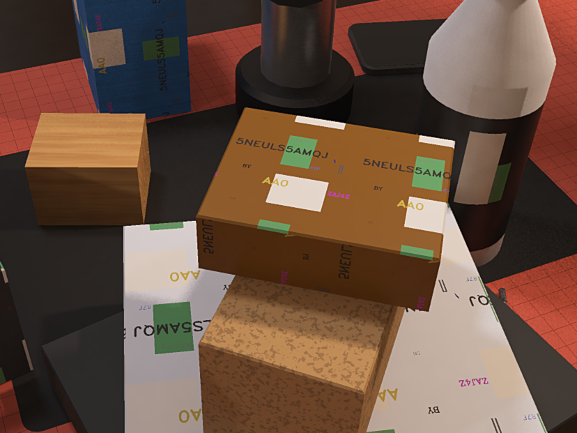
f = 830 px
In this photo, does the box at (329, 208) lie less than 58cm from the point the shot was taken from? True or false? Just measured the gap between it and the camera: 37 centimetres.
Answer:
true
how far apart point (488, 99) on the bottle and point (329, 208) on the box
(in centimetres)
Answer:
Measured in 3D, the distance from point (488, 99) on the bottle to point (329, 208) on the box is 17.8cm.
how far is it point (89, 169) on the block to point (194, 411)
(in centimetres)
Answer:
In the real scene, point (89, 169) on the block and point (194, 411) are separated by 22.7cm, point to point.
